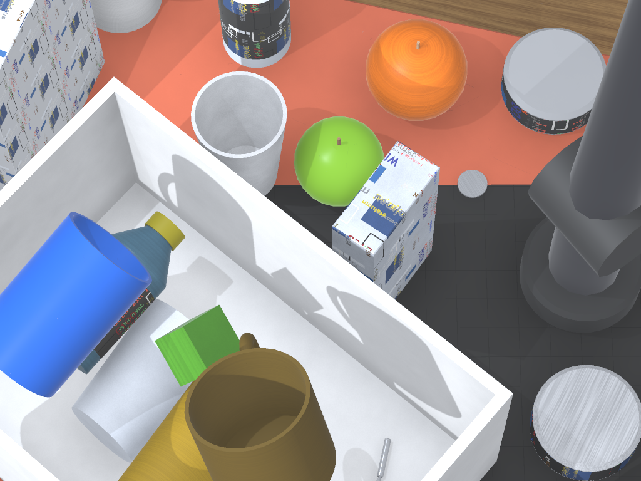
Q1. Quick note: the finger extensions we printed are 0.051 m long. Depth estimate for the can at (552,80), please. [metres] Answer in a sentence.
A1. Relative to the camera, the can at (552,80) sits at a depth of 1.7 m.

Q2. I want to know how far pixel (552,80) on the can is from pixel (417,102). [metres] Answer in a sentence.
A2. As the crow flies, pixel (552,80) on the can to pixel (417,102) is 0.1 m.

